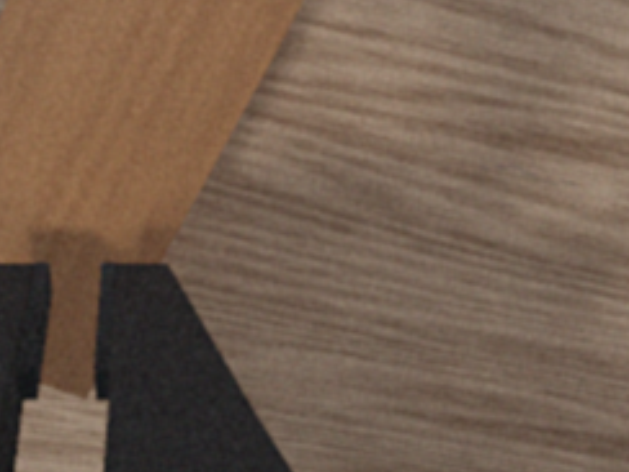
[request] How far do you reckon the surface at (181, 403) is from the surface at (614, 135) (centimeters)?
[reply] ~10.6 cm
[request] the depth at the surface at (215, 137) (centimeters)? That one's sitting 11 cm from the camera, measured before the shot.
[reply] 11 cm
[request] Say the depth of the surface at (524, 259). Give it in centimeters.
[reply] ~16.4 cm
